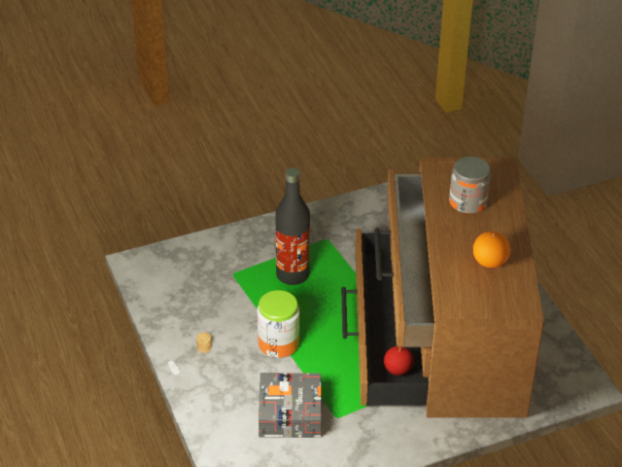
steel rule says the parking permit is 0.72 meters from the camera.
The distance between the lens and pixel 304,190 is 4.88 meters.
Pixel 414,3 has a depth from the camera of 5.43 meters.
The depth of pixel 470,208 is 2.95 meters.
